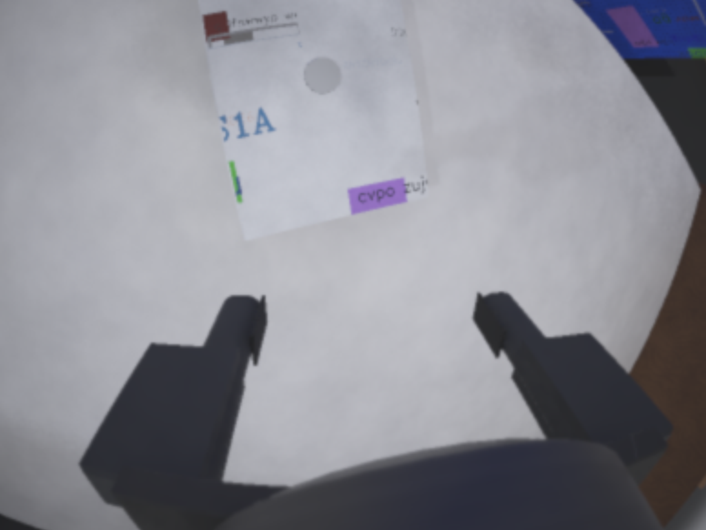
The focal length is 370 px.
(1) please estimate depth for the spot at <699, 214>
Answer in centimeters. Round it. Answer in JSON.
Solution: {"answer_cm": 44}
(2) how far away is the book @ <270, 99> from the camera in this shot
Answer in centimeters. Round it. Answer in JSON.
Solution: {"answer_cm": 19}
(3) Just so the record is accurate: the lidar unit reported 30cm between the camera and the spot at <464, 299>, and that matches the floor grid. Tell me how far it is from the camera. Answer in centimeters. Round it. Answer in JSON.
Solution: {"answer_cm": 30}
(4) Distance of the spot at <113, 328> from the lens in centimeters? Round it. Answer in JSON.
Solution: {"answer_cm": 21}
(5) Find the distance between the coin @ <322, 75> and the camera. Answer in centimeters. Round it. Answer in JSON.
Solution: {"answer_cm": 19}
